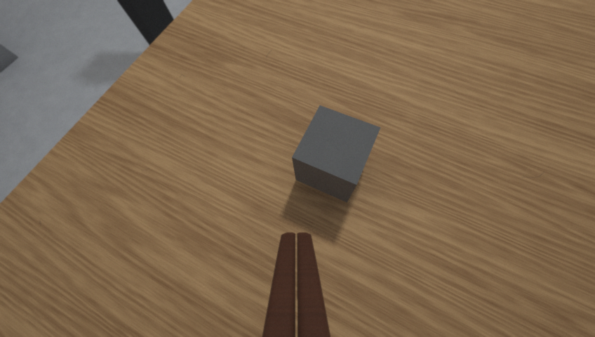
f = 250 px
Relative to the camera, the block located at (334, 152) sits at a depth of 0.158 meters.
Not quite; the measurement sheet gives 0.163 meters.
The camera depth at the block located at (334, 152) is 0.163 meters.
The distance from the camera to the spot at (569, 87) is 0.225 meters.
